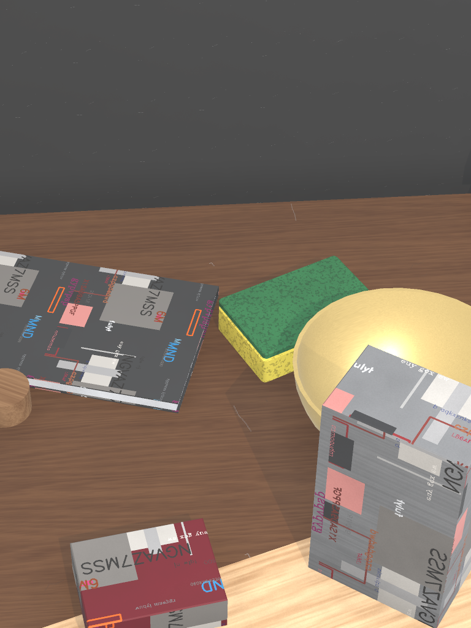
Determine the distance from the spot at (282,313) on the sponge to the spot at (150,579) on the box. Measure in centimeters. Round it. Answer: My estimate is 26 centimeters.
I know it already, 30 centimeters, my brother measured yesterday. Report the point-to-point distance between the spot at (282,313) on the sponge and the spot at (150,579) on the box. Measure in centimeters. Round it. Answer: It's 30 centimeters.
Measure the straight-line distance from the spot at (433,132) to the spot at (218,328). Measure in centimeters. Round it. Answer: It comes to 32 centimeters.
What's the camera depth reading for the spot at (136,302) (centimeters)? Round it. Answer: 128 centimeters.
